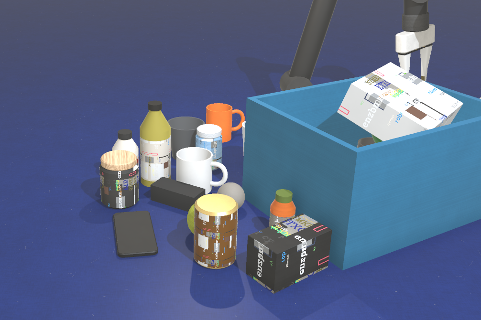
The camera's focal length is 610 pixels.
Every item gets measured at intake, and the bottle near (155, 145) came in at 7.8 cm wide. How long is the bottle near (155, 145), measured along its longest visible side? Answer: 21.4 cm.
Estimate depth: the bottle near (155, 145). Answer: 156.8 cm.
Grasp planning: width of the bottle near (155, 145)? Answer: 7.8 cm.
